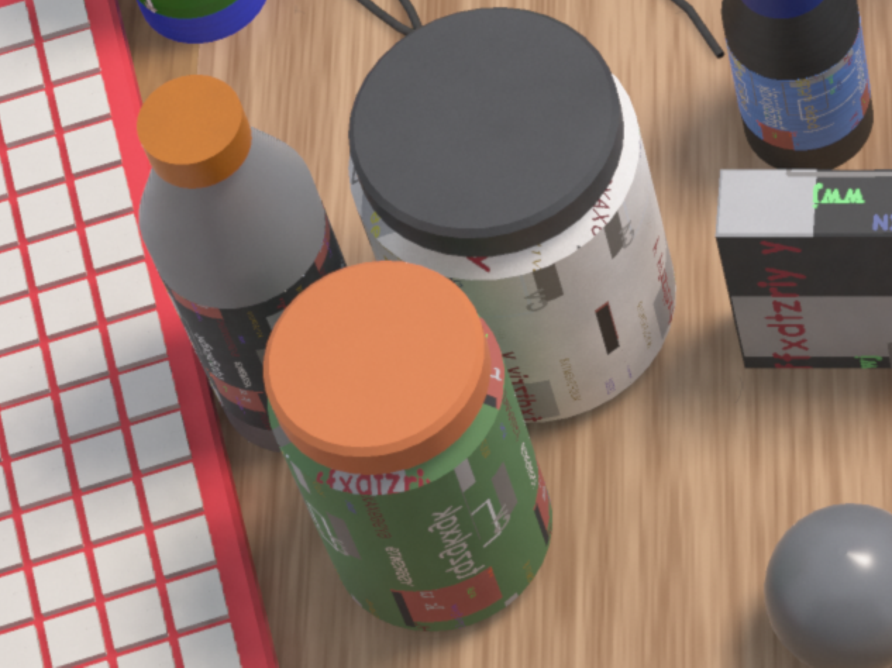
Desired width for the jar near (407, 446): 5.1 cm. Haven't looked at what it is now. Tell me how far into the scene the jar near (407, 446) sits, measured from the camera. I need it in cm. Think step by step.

Physical size ≈ 6.7 cm
Edge pixels: (300, 492), (516, 399)
Apparent size = √((516 - 300)² + (492 - 399)²) = 235 px
Focal length ≈ 3770 px
Distance from the camera = focal length · physical size / apparent size = 3770 · 6.7 / 235 = 107.5 cm
